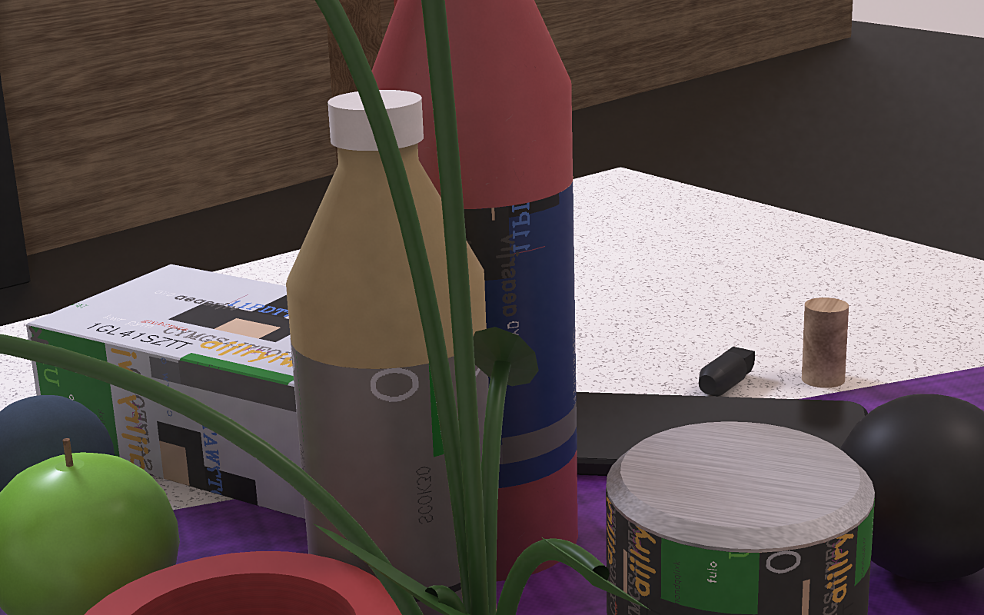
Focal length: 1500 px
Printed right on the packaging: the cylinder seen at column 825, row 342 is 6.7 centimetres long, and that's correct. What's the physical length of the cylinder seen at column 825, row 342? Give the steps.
Real size ≈ 6.7 cm (given)
So the length is 6.7 cm.
